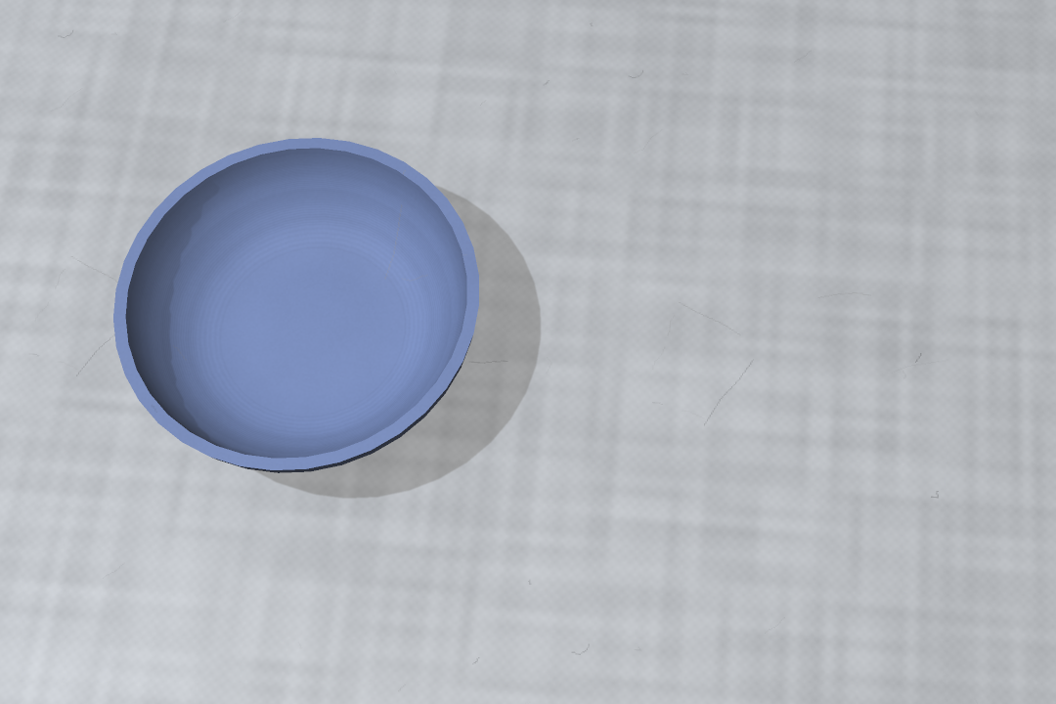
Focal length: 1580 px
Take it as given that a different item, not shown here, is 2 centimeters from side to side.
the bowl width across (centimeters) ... 9
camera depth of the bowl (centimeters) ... 41
